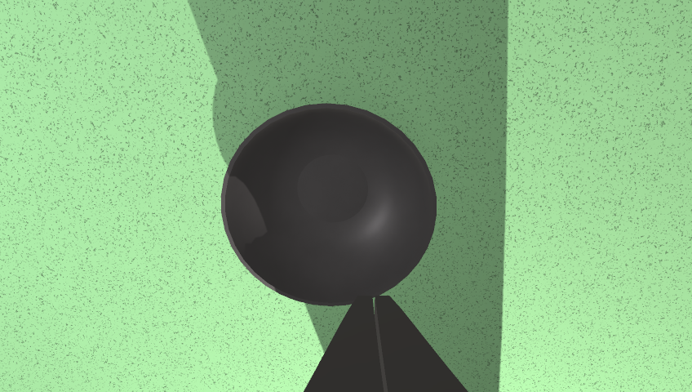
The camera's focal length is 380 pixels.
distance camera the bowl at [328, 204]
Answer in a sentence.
Seen from the camera, the bowl at [328, 204] lies at a depth of 32.7 cm.
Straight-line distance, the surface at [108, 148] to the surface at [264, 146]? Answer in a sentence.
Taking depth into account, the surface at [108, 148] and the surface at [264, 146] are 14.3 cm apart.
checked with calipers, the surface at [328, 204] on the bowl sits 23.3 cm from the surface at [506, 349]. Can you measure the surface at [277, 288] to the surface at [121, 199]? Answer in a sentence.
Going straight from the surface at [277, 288] to the surface at [121, 199] covers 16.6 cm.
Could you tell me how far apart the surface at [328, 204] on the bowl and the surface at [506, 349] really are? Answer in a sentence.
The 3D distance between the surface at [328, 204] on the bowl and the surface at [506, 349] comes to 23.3 cm.
